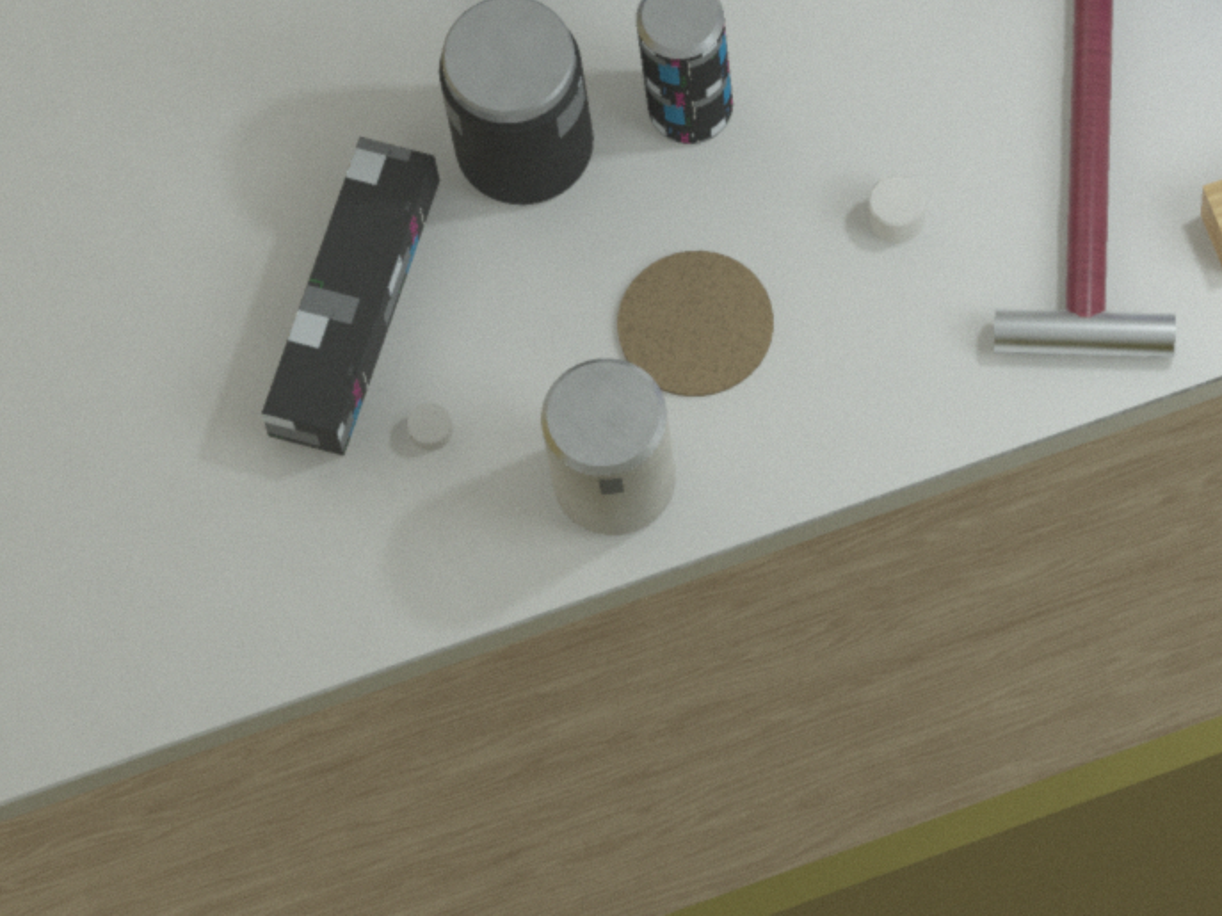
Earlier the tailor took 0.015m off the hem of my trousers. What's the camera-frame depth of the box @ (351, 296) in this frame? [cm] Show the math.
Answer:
Physical span ≈ 5.6 cm
Edges: (309, 281), (394, 311)
Apparent span = √((394 − 309)² + (311 − 281)²) = 90 px
Focal length ≈ 5850 px
Depth = focal length × physical span / apparent span = 5850 × 5.6 / 90 = 364.0 cm
